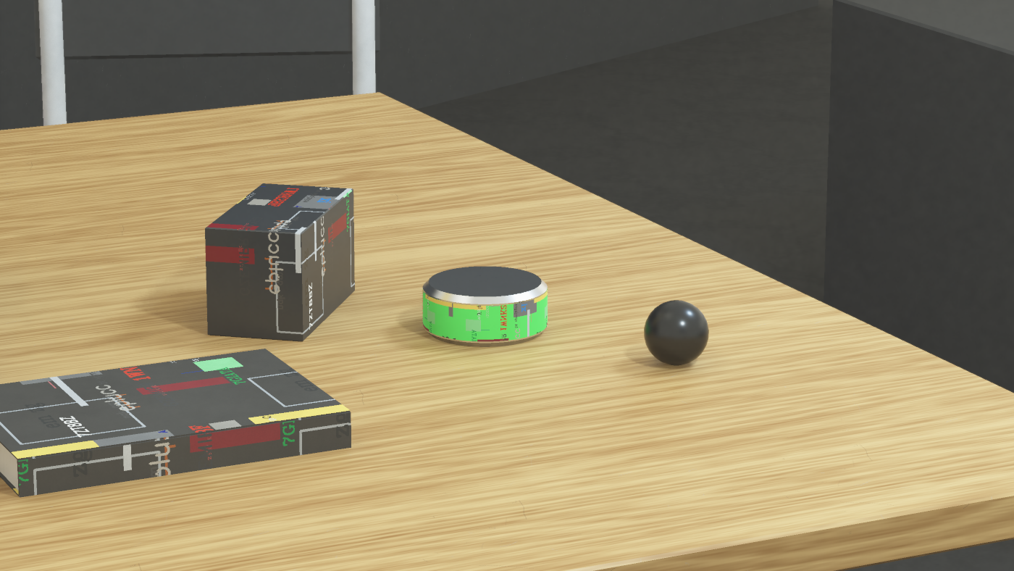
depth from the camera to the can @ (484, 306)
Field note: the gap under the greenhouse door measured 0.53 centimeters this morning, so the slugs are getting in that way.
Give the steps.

Real size ≈ 8.4 cm
Edge pixels: (422, 306), (547, 306)
Apparent size = 547 − 422 = 125 px
Focal length ≈ 3040 px
Distance = focal length × real size ÷ apparent size = 3040 × 8.4 ÷ 125 = 204.3 cm
